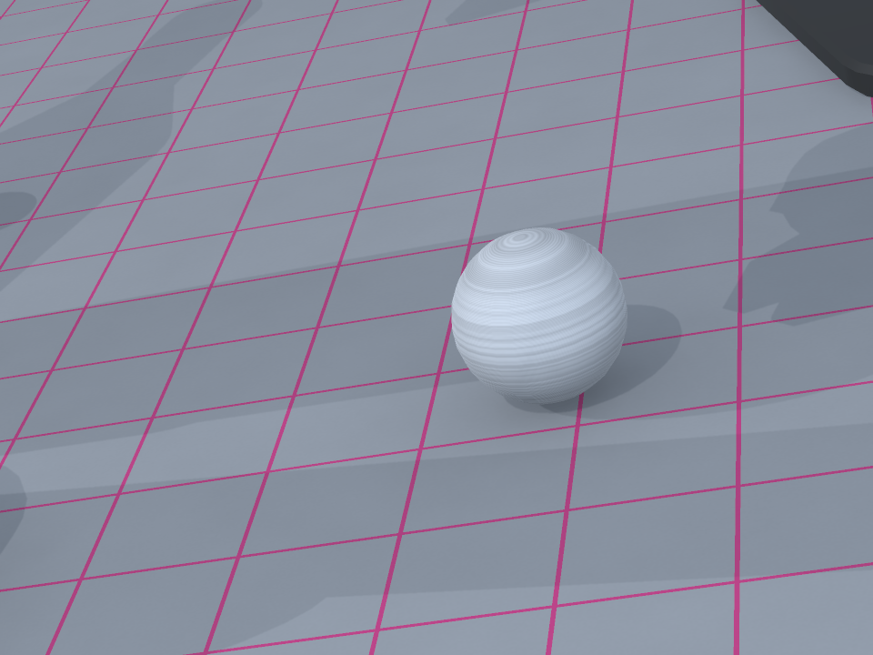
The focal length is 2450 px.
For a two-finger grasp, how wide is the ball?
39 mm
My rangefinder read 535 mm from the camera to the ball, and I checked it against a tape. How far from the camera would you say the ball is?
535 mm
